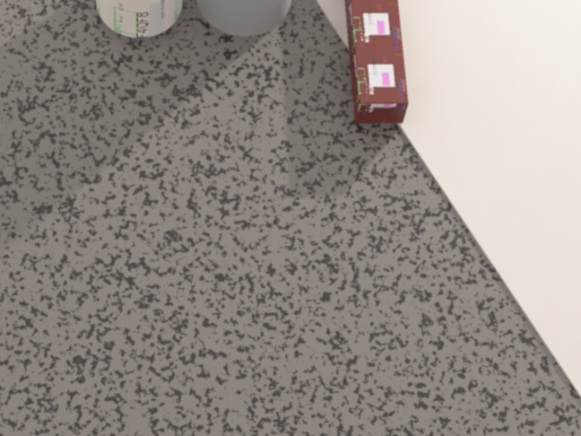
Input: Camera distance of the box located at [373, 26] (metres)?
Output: 1.41 m
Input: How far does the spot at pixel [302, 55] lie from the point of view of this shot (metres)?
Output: 1.44 m
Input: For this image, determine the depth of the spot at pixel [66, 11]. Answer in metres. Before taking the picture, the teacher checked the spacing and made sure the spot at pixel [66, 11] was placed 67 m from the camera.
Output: That 67 m doesn't fit this picture. I'd estimate 1.44 m.
